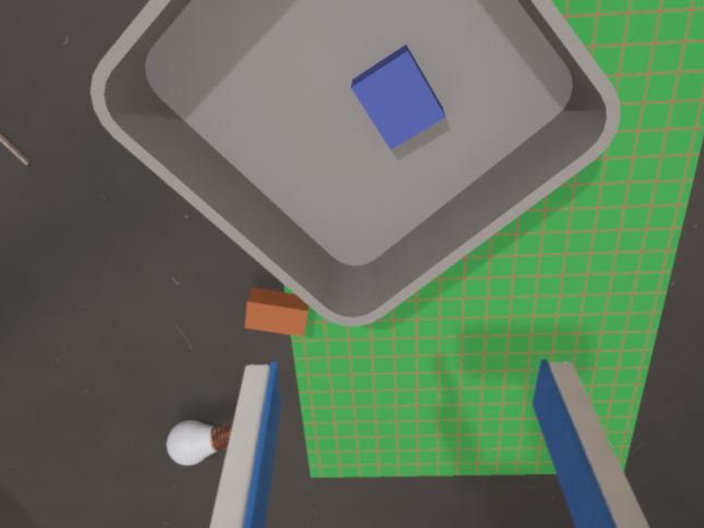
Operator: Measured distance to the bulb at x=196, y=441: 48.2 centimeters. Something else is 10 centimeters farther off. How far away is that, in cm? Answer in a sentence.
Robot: Going by the figure you gave, it's 58.2 centimeters.
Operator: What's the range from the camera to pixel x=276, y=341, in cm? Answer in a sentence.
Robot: Along the camera's viewing axis, pixel x=276, y=341 is 46.3 centimeters out.
